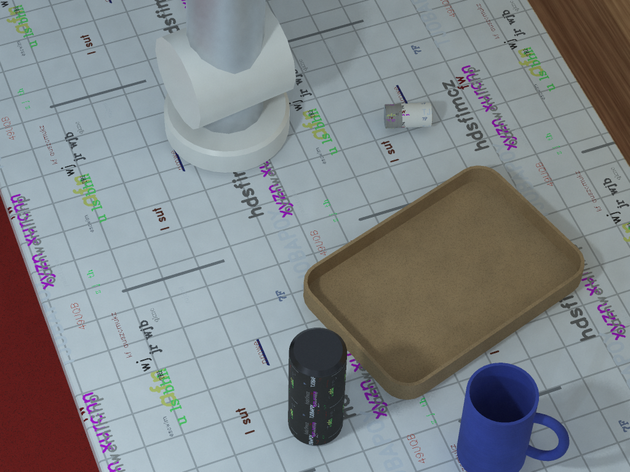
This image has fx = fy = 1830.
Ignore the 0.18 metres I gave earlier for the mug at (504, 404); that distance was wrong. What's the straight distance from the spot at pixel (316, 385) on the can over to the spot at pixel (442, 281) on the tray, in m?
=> roughly 0.26 metres
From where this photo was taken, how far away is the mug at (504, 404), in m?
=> roughly 1.74 metres
